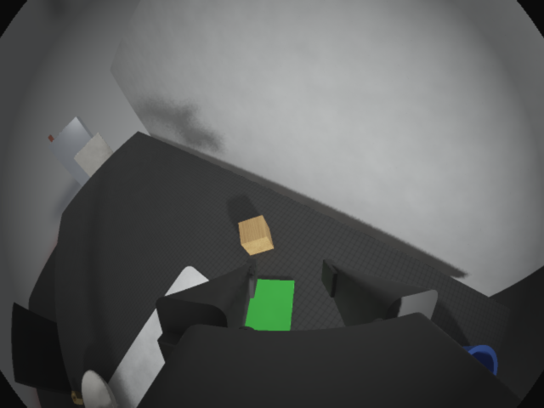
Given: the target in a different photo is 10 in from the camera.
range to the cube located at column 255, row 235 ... 12 in
